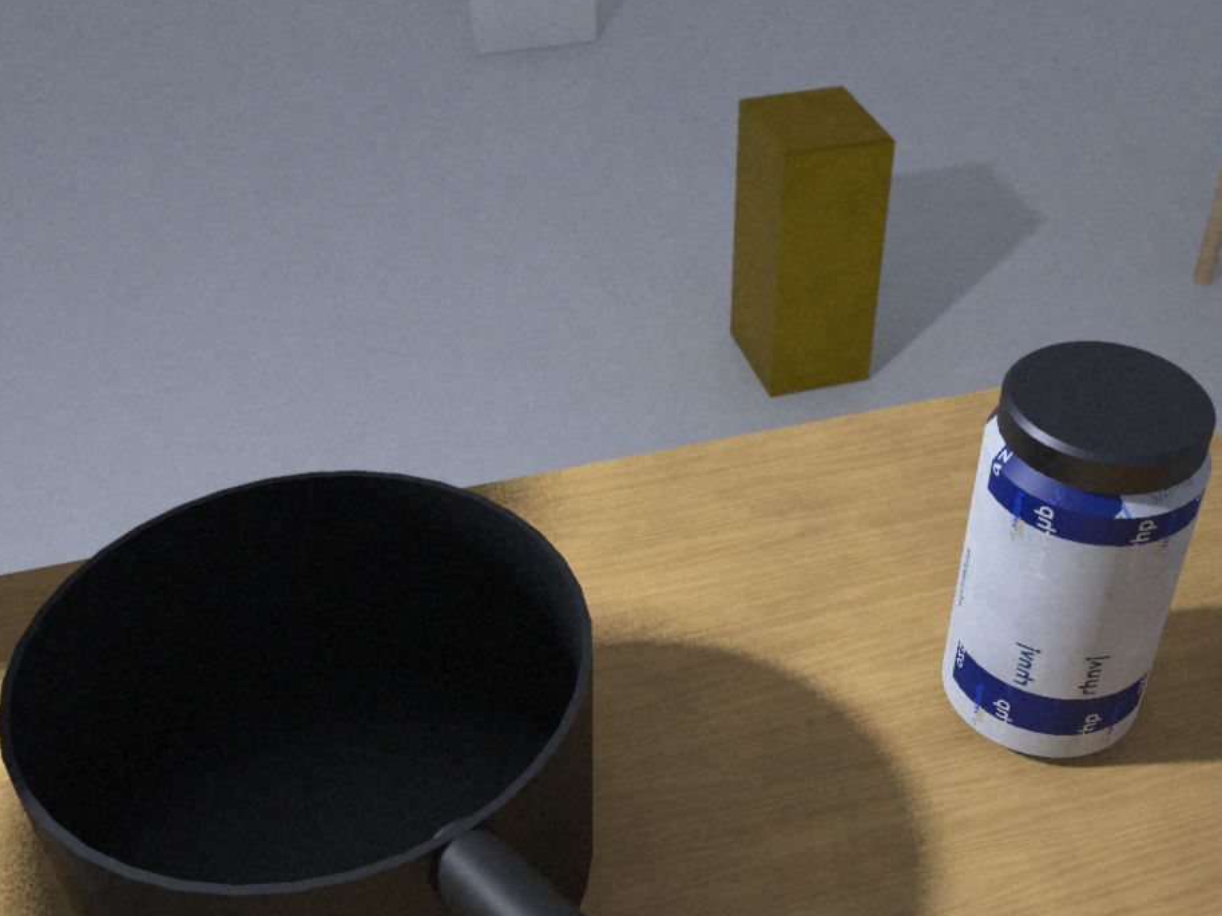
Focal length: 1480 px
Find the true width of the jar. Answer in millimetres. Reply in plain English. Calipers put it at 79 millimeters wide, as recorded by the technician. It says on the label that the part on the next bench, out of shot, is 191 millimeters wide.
79 millimeters
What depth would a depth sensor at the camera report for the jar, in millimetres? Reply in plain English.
530 millimeters from the camera.
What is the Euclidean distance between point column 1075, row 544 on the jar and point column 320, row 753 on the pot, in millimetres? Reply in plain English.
Straight line: 309 millimeters.
